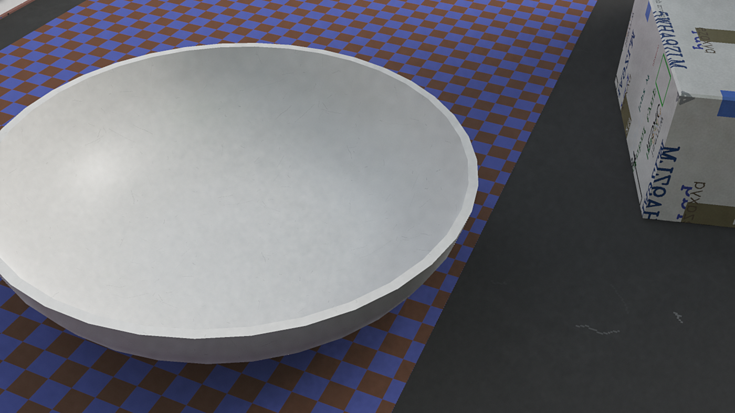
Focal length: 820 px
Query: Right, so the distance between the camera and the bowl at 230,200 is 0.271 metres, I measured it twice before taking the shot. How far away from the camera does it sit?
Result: 0.271 metres
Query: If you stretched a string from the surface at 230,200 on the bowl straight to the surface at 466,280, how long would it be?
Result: 0.082 metres
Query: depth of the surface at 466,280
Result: 0.249 metres
